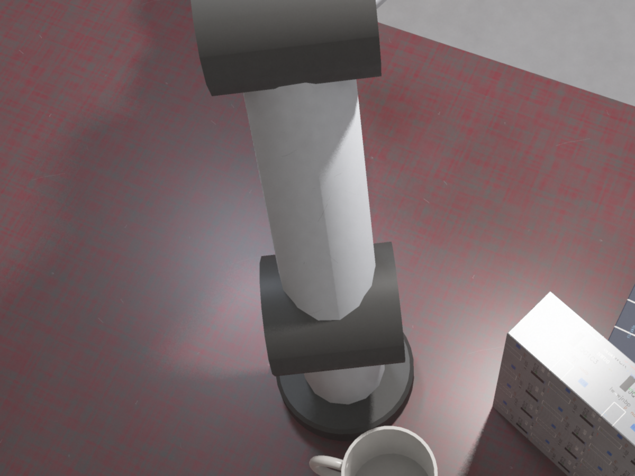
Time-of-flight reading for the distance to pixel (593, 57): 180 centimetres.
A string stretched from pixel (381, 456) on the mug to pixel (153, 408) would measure 19.6 centimetres.
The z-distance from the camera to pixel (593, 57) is 180 centimetres.
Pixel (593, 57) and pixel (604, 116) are 83.5 centimetres apart.
